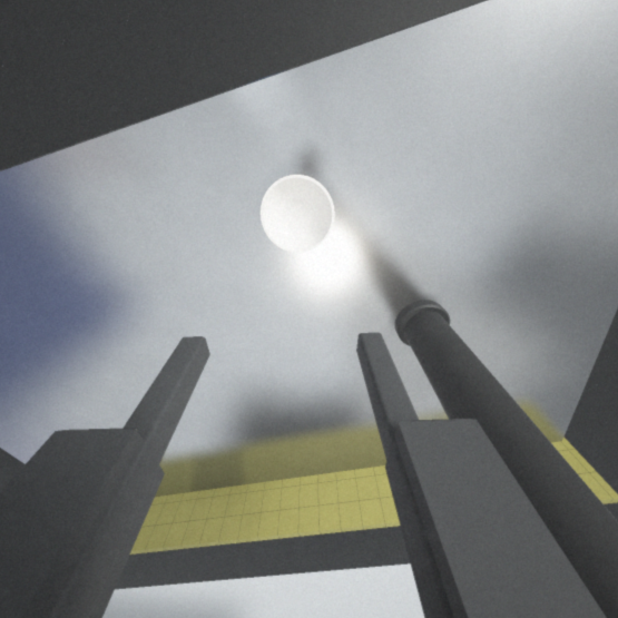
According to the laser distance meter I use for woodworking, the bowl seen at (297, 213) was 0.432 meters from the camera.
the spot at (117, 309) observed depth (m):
0.534
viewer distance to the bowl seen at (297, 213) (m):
0.432
